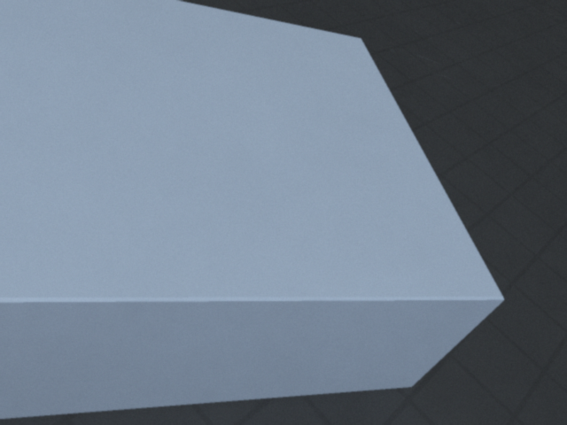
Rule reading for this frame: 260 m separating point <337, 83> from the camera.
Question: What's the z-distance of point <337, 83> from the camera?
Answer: That 260 m doesn't fit this picture. I'd estimate 264 mm.

